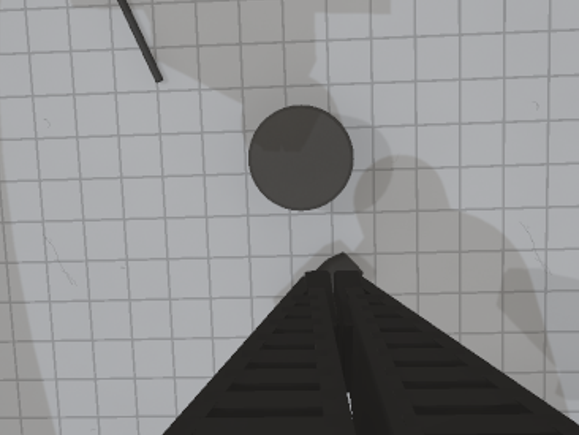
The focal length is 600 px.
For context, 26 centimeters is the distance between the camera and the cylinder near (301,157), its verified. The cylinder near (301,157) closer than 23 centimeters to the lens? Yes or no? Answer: No
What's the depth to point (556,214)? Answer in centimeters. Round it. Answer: 28 centimeters
